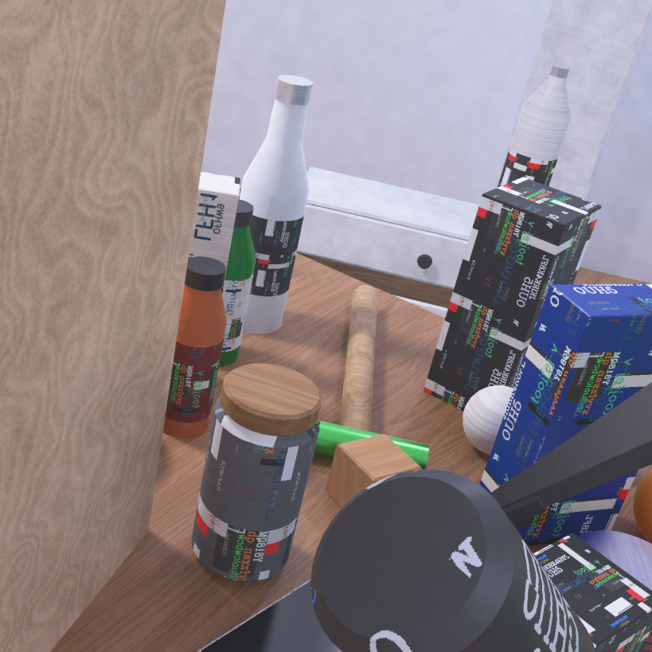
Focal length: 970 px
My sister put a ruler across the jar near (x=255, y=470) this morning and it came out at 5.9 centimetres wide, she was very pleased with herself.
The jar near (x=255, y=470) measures 5.9 centimetres across.
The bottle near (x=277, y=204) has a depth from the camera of 79.9 centimetres.
